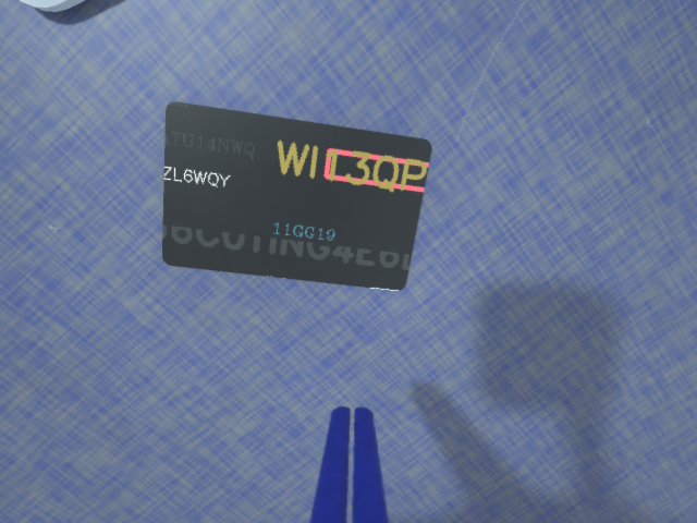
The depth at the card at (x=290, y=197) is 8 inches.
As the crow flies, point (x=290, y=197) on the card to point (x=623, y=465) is 10 inches.
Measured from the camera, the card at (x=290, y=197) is 8 inches away.
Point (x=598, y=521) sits 10.9 inches from the camera.
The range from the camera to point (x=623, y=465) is 10.5 inches.
